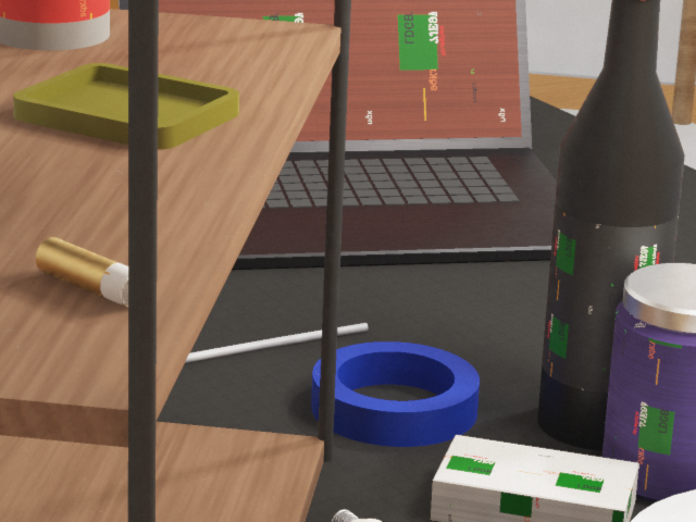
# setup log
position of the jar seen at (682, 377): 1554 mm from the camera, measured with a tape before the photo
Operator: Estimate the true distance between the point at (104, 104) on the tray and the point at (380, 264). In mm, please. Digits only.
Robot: 763
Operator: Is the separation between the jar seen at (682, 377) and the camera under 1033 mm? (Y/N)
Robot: N.
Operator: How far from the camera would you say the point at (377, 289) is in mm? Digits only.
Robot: 1984
